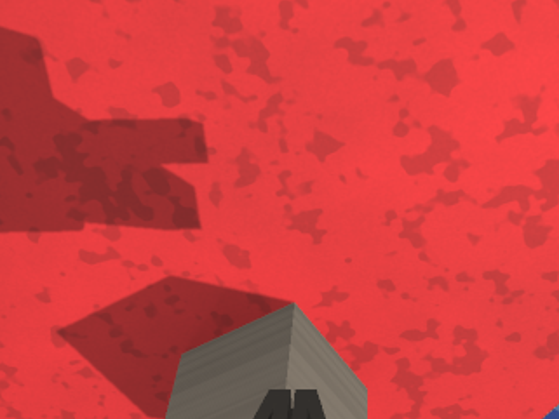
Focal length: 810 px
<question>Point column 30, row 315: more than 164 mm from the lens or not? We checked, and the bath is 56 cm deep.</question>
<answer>Yes.</answer>
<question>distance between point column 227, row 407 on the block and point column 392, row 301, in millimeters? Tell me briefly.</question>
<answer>They're about 44 mm apart.</answer>
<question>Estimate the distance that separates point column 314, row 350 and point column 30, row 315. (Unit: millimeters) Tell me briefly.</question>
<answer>That's roughly 66 mm.</answer>
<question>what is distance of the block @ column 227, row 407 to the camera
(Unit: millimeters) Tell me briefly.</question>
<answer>The depth is 176 mm.</answer>
